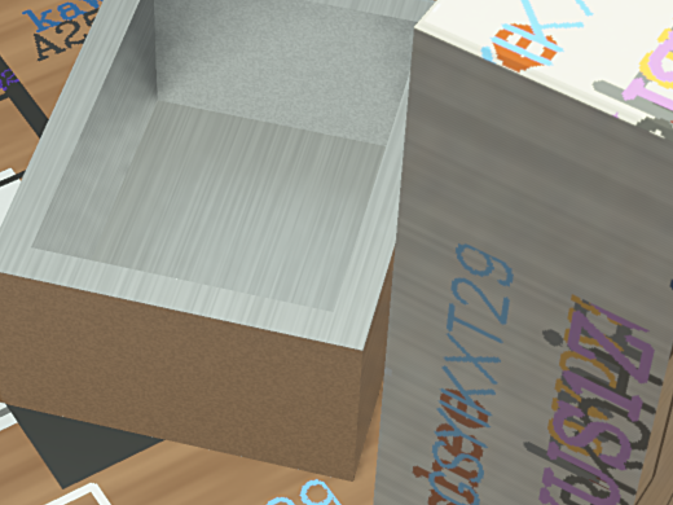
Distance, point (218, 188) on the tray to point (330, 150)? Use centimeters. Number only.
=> 2.6
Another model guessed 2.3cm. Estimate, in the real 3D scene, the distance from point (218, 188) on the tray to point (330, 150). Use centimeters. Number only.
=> 2.6
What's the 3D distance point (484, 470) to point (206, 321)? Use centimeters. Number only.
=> 10.4
